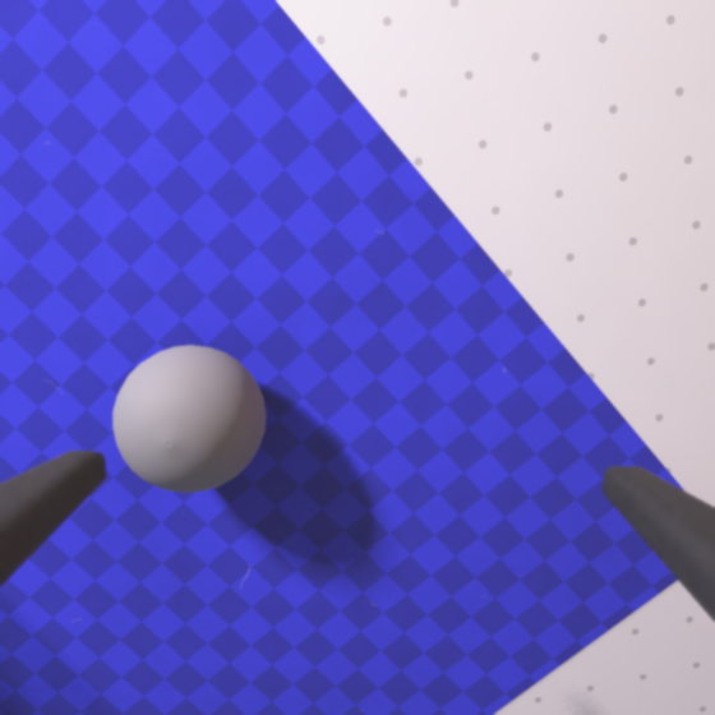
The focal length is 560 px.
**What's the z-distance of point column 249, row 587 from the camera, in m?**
0.266 m.

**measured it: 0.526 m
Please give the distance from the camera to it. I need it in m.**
0.526 m.

